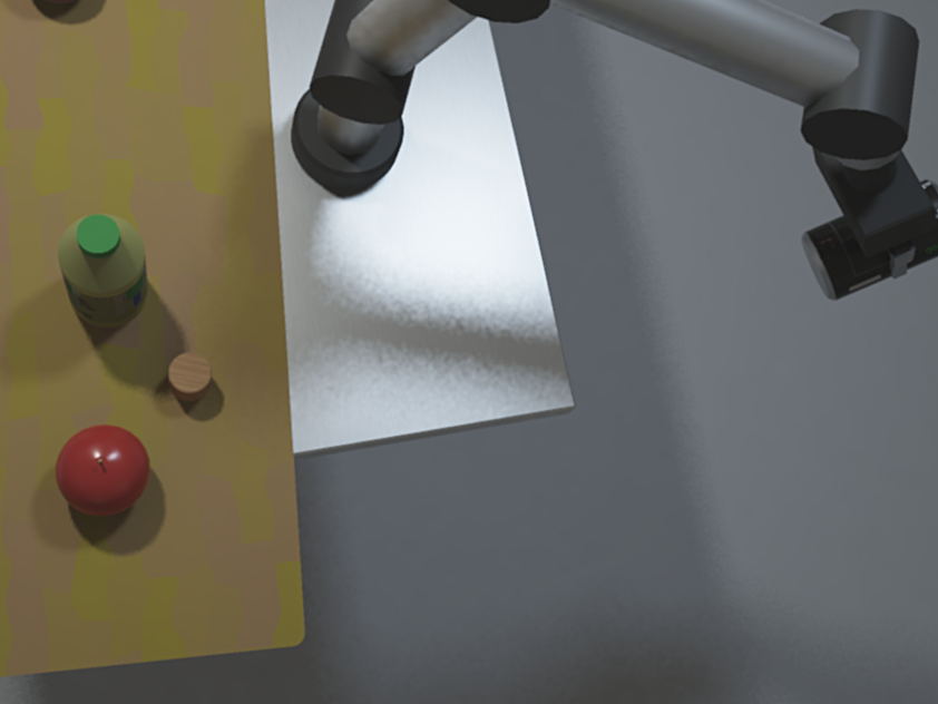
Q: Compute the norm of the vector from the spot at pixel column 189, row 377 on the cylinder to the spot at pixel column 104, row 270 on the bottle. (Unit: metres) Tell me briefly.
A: ~0.122 m
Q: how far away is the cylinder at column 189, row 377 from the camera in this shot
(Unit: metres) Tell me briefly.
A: The cylinder at column 189, row 377 sits about 1.059 m away.
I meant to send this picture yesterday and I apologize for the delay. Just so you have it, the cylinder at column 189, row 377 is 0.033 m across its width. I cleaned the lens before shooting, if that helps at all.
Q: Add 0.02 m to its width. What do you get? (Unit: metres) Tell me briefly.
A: That comes to 0.053 m.
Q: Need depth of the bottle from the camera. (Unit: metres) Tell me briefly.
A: Depth: 0.983 m.
